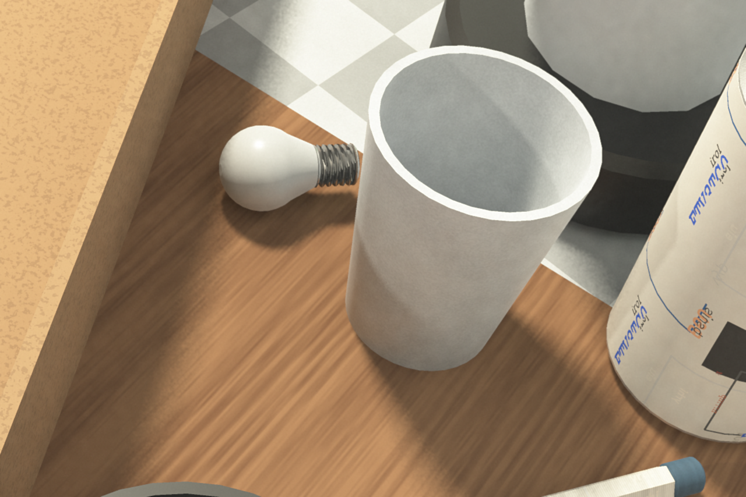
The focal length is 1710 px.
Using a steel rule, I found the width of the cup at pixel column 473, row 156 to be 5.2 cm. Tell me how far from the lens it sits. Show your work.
Physical span = 5.2 cm (given)
Opposite edges: (358, 197), (567, 223)
Apparent span = sqrt((567 - 358)^2 + (223 - 197)^2) = 211 px
Depth = focal length * physical span / apparent span = 1710 * 5.2 / 211 = 42.1 cm
